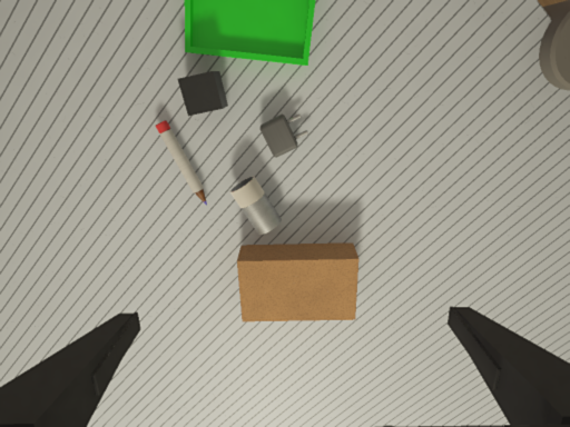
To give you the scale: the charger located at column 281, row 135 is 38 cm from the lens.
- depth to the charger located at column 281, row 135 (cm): 38
